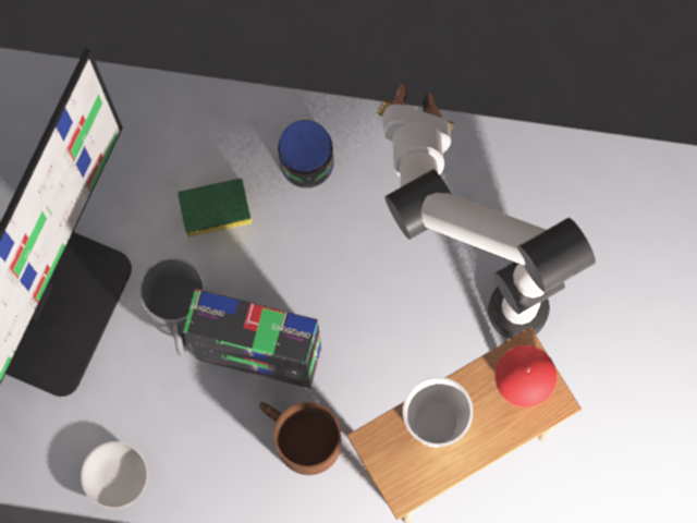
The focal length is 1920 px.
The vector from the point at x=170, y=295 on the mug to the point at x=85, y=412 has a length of 0.2 m.
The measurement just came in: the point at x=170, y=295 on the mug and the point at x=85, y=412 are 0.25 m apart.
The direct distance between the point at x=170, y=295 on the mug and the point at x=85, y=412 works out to 0.25 m.
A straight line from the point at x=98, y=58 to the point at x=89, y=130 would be 1.49 m long.
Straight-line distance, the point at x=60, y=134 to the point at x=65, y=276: 0.46 m.
